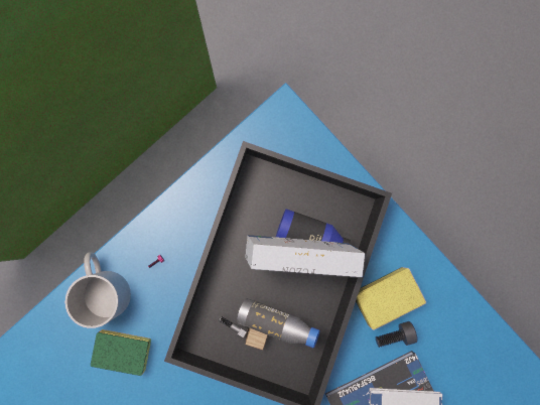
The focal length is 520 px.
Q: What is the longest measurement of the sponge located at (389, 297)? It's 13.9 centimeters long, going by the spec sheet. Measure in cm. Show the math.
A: True span ≈ 13.9 cm (given)
So the length is 13.9 cm.
